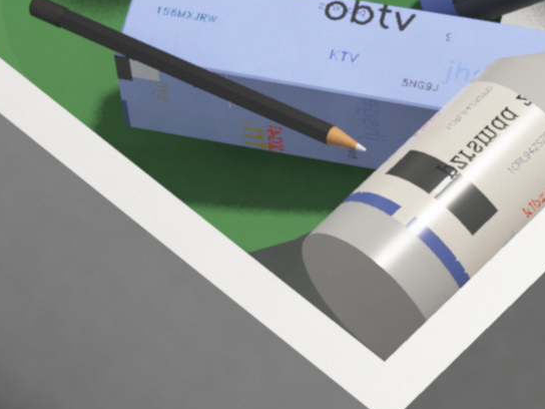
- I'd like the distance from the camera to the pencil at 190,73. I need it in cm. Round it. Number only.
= 92
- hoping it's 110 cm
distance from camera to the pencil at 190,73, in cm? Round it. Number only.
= 92
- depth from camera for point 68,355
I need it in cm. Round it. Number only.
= 90
